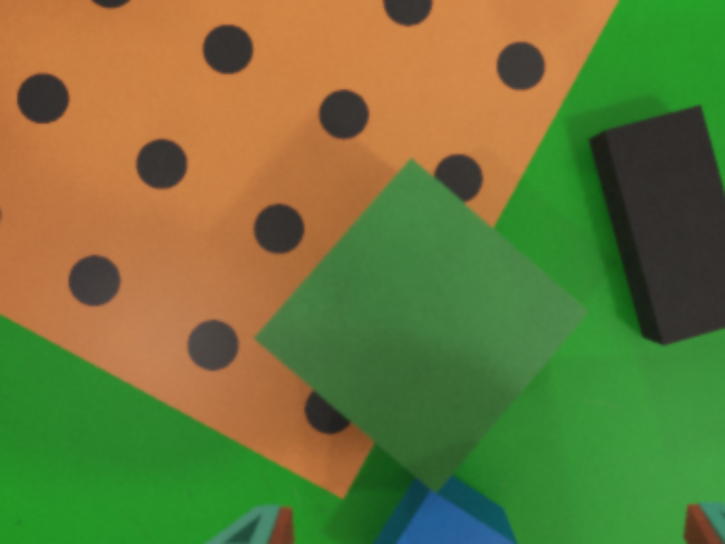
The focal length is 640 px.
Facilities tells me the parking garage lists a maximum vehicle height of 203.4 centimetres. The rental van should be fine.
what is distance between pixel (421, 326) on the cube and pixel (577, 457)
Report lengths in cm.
7
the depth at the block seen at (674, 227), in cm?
14
